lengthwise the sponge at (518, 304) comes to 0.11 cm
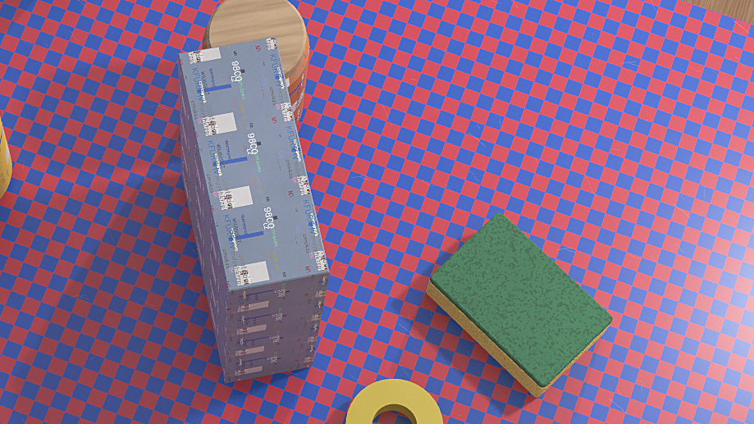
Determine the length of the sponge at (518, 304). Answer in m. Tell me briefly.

0.11 cm can't be right. It looks like about 0.11 m.

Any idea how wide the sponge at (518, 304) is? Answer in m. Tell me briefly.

0.08 m wide.

